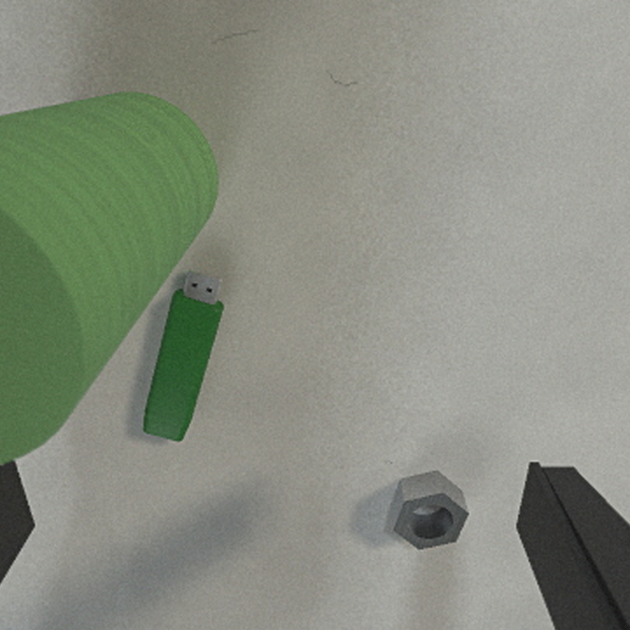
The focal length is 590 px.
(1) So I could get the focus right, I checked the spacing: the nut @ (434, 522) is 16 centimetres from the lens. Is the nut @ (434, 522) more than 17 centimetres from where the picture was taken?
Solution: No.
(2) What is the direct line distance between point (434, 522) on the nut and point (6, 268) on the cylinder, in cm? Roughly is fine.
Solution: 14
